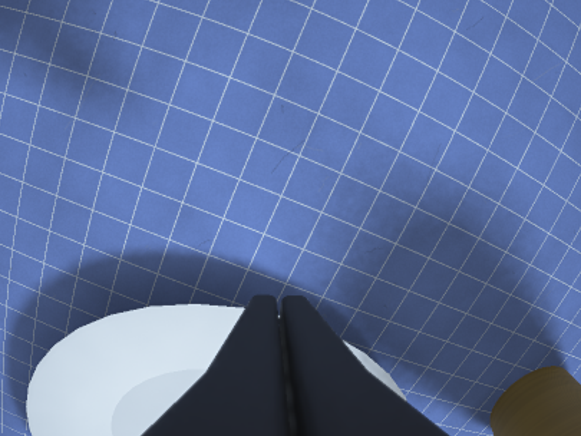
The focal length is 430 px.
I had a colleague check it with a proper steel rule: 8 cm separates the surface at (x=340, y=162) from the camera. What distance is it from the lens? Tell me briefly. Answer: The depth of the surface at (x=340, y=162) is 8 cm.
